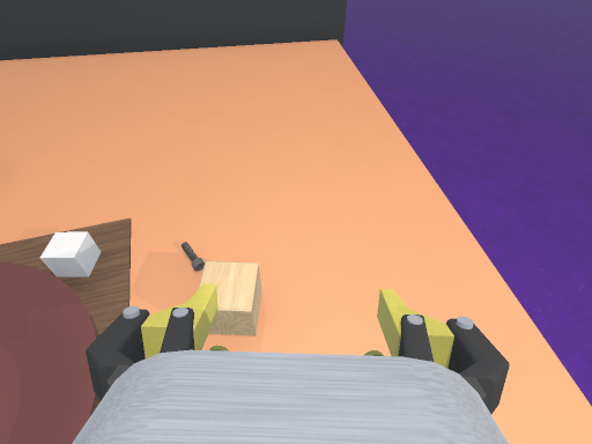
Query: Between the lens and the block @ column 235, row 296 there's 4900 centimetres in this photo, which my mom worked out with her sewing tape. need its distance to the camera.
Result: I think there's been a mix-up: it looks like 21.3 centimetres, not 4900 centimetres.
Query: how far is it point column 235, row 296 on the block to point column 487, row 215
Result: 119.3 centimetres
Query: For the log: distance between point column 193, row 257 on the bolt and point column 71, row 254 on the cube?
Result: 8.5 centimetres
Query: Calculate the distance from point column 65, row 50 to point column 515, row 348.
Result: 70.6 centimetres
